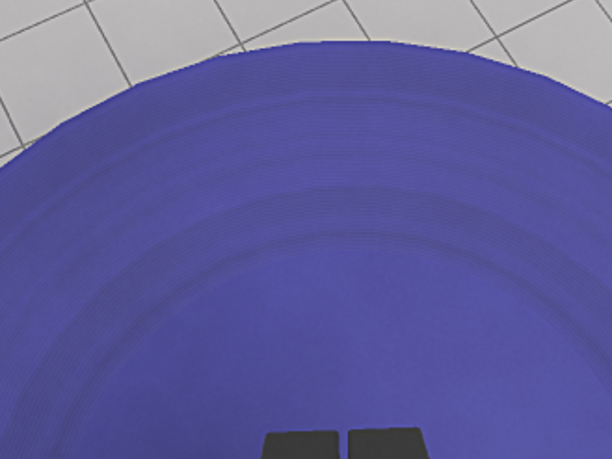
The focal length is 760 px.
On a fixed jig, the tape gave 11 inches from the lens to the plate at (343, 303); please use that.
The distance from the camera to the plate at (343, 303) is 11 inches.
